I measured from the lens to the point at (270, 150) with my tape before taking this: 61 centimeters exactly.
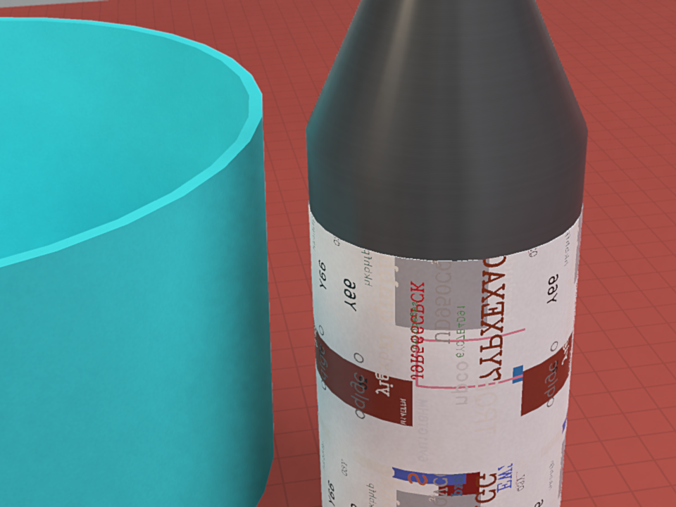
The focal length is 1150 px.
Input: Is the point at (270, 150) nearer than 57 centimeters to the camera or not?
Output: Nope.
